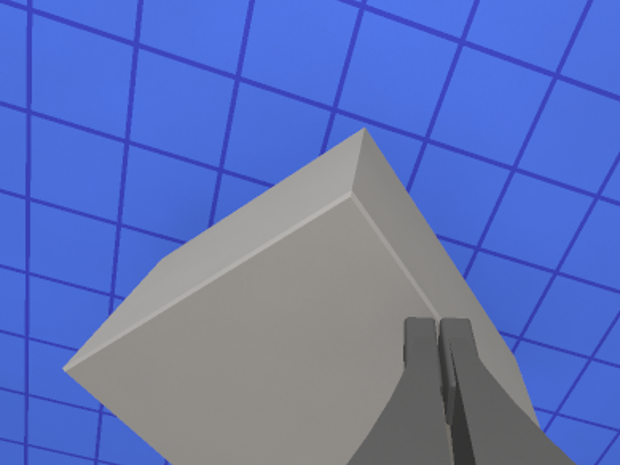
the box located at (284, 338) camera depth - 113 millimeters.
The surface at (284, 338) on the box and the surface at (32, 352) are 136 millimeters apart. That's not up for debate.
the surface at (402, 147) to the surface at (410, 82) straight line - 19 millimeters.
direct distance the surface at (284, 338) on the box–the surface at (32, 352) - 136 millimeters.
